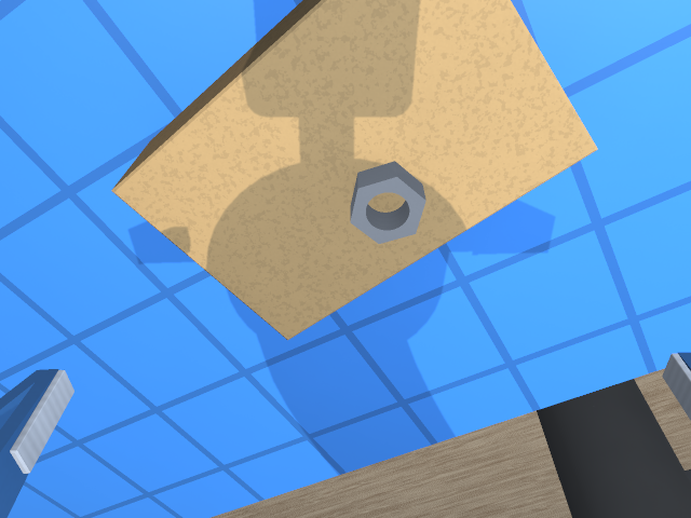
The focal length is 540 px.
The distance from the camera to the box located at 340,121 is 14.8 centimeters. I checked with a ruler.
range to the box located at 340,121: 14.8 centimeters
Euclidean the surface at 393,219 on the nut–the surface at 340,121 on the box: 3.2 centimeters
